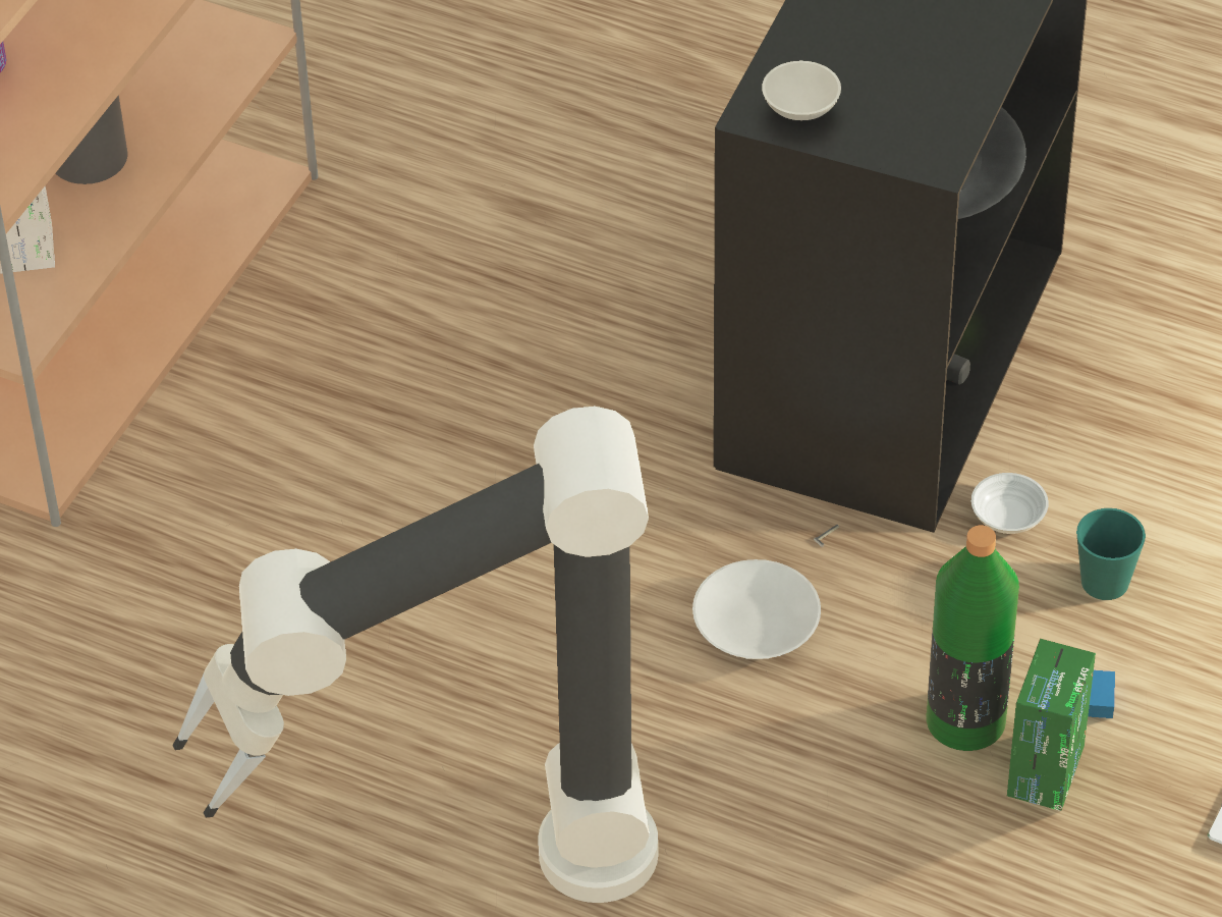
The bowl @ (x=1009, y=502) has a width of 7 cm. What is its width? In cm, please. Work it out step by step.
Actual span: about 7.0 cm (given)
No estimate is needed, so the answer is 7.0 cm.
